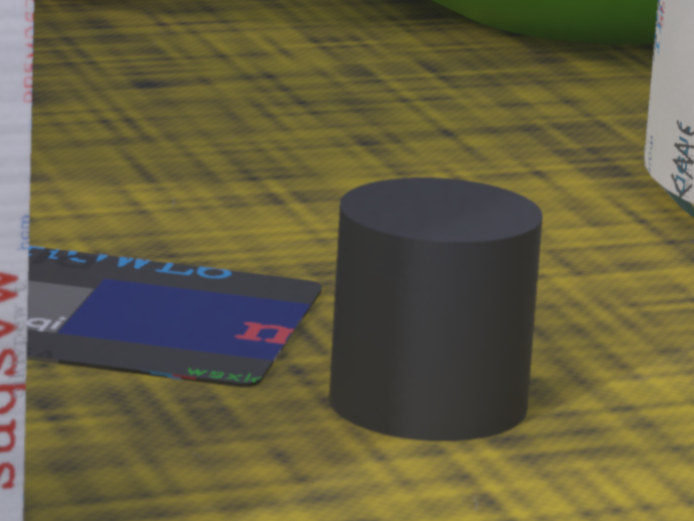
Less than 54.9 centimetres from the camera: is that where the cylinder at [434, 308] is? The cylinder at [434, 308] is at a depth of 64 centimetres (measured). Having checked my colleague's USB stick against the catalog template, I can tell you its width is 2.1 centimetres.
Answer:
nope
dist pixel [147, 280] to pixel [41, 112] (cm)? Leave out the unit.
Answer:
13.5
